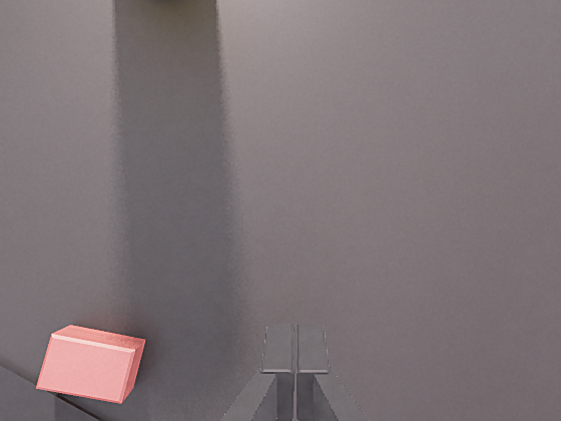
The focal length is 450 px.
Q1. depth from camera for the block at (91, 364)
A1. 0.198 m.

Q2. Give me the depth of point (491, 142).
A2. 0.251 m.

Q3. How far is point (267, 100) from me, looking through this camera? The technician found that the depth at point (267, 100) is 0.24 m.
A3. 0.24 m.

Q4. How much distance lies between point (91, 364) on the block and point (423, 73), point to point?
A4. 0.222 m.

